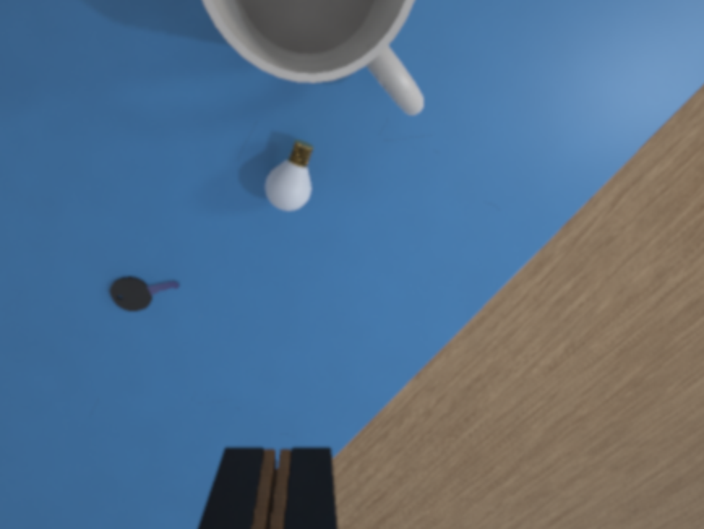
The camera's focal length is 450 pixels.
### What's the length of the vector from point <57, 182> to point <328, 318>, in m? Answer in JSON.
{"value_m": 0.193}

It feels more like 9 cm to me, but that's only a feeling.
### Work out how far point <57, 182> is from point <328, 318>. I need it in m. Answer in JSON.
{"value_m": 0.193}

